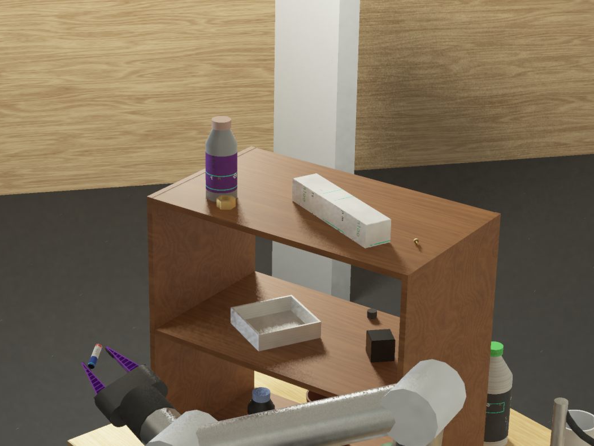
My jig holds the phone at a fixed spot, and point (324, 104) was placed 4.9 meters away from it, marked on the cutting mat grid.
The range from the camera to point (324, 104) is 4.9 meters.
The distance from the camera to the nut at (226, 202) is 2.45 meters.
